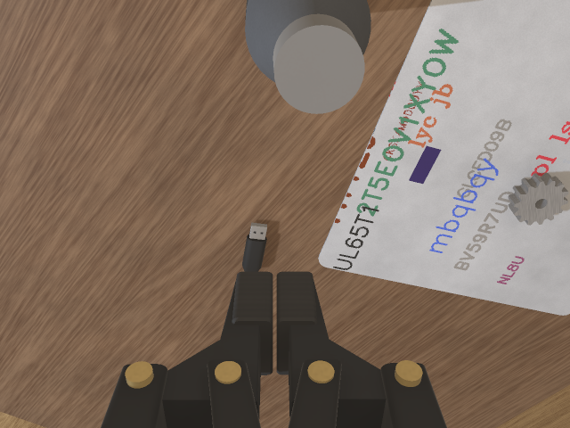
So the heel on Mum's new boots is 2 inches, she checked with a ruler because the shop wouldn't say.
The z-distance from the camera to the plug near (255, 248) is 15.5 inches.
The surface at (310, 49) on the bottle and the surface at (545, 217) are 11.5 inches apart.
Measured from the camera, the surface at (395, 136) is 13.9 inches away.
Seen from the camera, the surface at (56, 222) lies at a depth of 15.2 inches.
